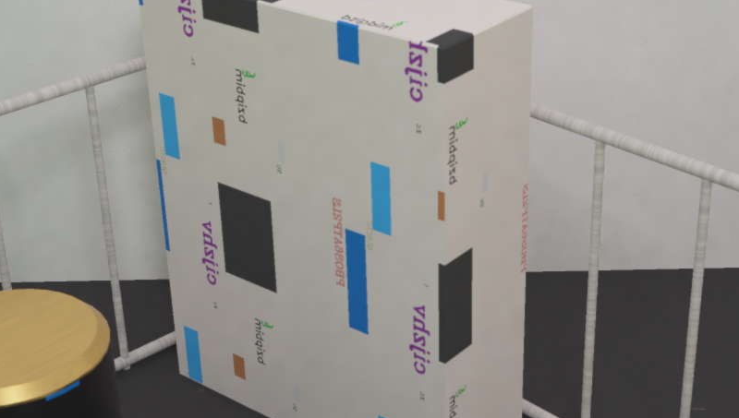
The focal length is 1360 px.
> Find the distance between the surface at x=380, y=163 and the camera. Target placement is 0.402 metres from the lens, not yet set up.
Along the camera's viewing axis, the surface at x=380, y=163 is 0.51 metres out.
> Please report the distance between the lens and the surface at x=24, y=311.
The surface at x=24, y=311 sits 0.495 metres from the camera.
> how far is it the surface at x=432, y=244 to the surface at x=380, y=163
In the real scene, the surface at x=432, y=244 and the surface at x=380, y=163 are separated by 0.036 metres, point to point.
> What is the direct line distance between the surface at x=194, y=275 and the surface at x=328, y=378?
Going straight from the surface at x=194, y=275 to the surface at x=328, y=378 covers 0.082 metres.
